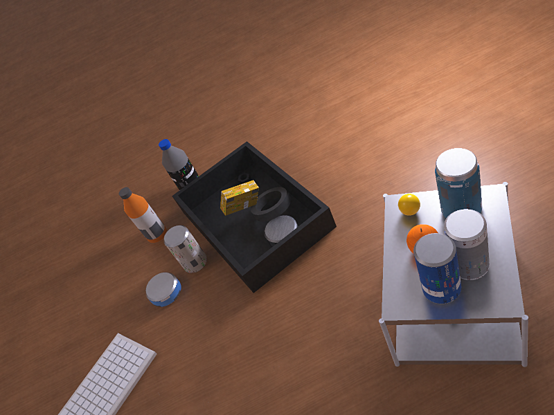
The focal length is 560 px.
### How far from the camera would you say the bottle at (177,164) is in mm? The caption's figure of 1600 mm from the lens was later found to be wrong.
1509

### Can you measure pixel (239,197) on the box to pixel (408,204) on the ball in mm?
471

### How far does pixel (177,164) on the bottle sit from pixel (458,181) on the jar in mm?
799

